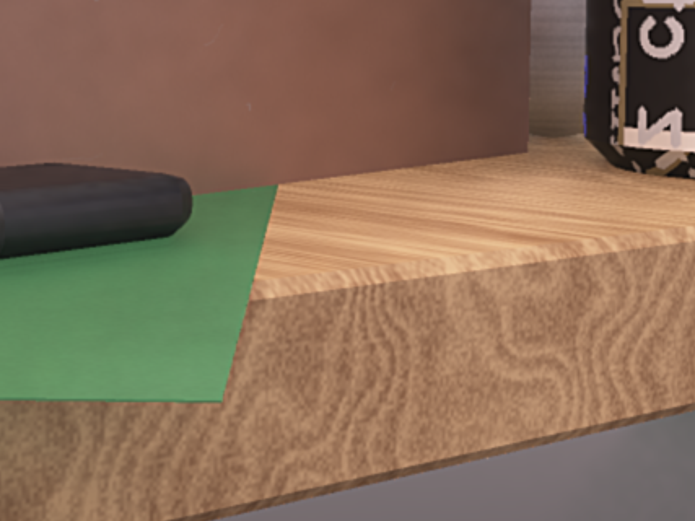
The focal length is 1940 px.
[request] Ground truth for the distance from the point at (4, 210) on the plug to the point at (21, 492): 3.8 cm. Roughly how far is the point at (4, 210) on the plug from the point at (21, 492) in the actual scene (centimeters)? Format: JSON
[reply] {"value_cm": 3.8}
